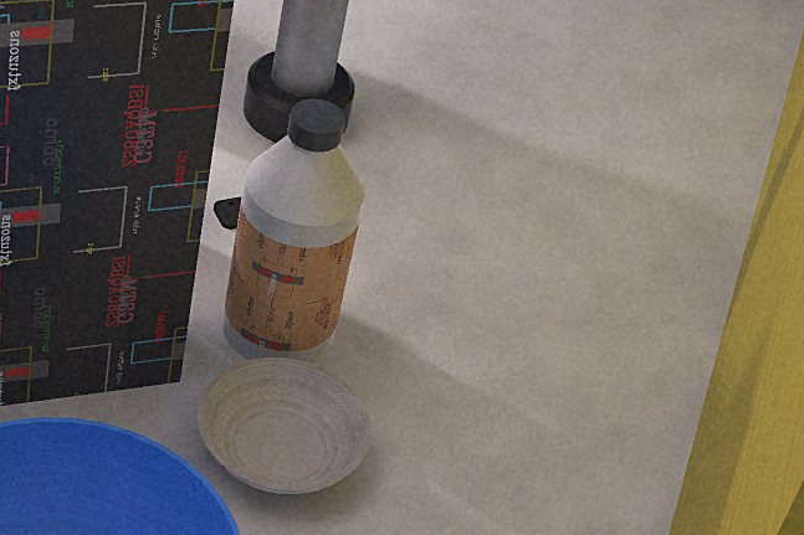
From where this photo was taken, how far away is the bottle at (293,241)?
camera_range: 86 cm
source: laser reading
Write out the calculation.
Distance ≈ 86.0 cm, as given
Answer: 86.0 cm
